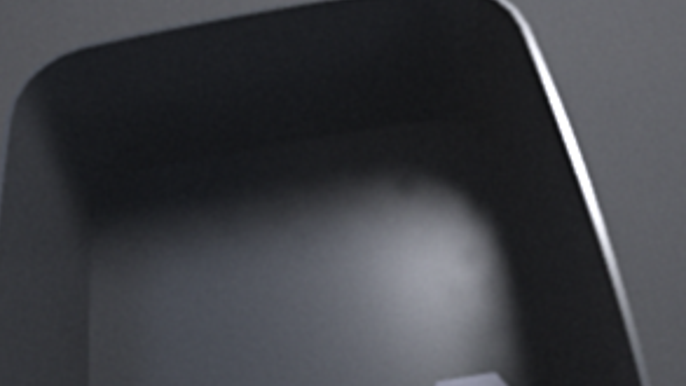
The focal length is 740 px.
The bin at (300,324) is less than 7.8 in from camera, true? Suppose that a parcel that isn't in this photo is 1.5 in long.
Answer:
no
